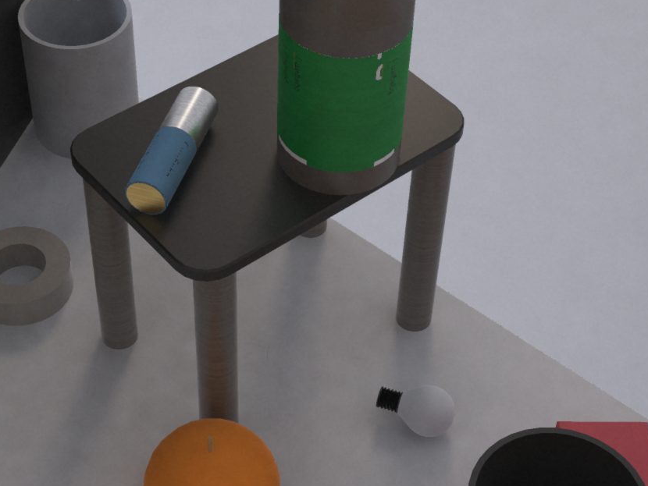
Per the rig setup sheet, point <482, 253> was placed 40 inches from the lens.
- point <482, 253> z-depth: 40 inches
